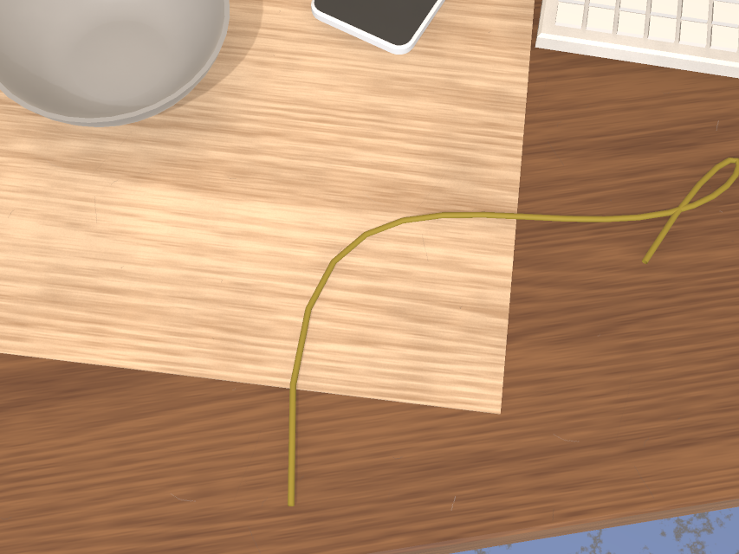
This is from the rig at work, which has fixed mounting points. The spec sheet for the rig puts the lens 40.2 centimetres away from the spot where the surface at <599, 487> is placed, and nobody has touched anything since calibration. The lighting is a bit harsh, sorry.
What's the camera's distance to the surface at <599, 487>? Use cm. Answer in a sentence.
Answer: Along the camera's viewing axis, the surface at <599, 487> is 40.2 centimetres out.
